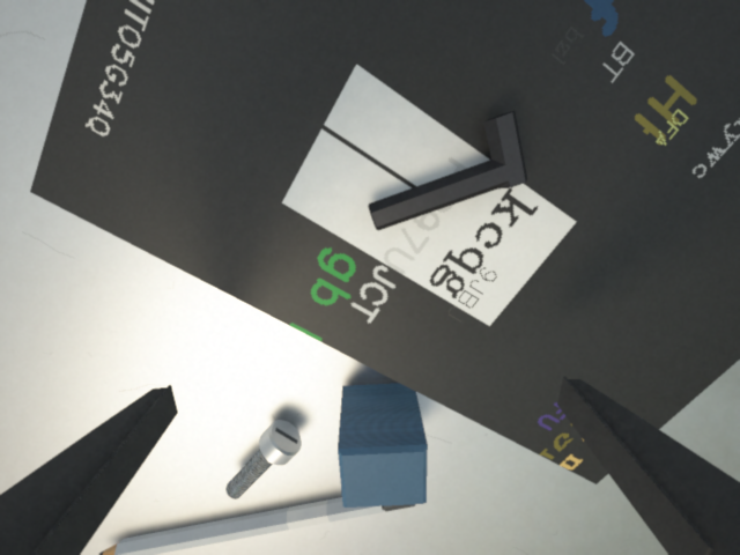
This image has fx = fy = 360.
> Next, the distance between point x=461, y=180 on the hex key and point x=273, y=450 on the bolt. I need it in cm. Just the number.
11.4
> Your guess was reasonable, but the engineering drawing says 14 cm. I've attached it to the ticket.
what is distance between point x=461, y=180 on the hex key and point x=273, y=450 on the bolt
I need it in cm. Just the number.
14
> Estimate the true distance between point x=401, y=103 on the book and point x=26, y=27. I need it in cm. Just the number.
12.8
